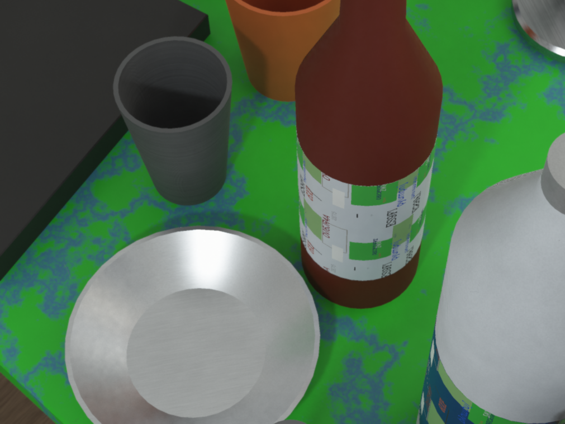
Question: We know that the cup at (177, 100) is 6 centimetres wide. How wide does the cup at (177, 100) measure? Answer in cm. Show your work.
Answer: Real size ≈ 6.0 cm, as given
There's nothing to calculate: the width is 6.0 cm.
